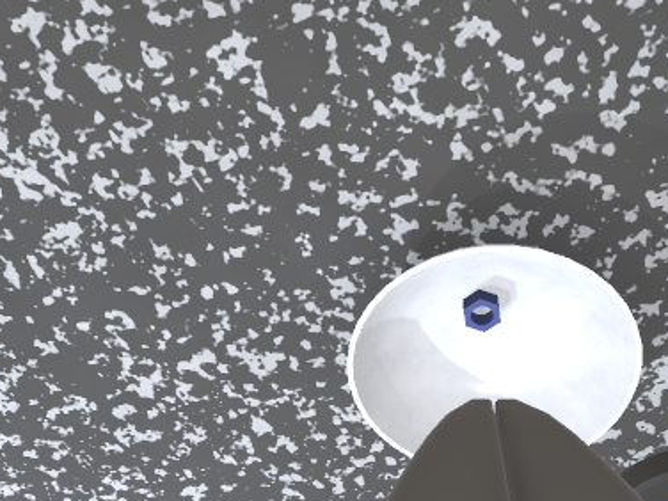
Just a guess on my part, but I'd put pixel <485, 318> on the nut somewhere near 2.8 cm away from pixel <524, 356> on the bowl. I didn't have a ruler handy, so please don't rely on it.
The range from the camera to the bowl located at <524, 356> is 42 cm.
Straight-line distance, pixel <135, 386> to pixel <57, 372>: 4.6 cm.
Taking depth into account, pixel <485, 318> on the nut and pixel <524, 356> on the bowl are 3.9 cm apart.
